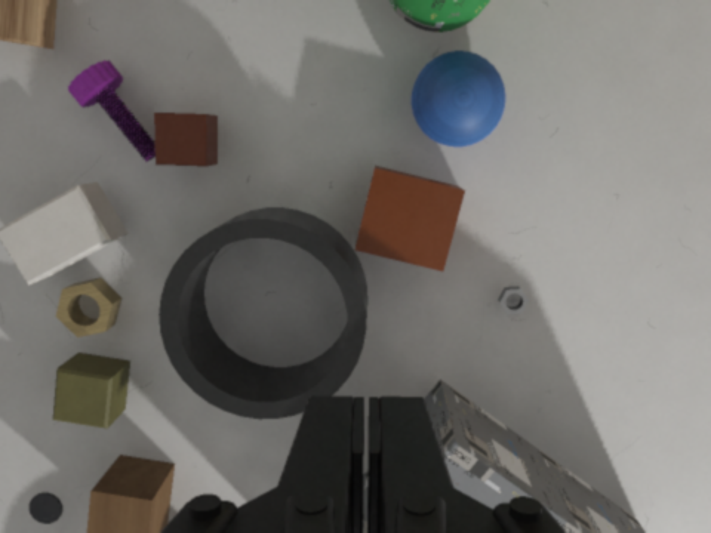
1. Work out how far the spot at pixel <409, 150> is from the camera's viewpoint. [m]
0.336 m
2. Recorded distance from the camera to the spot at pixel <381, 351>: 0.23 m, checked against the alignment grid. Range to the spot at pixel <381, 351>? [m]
0.23 m
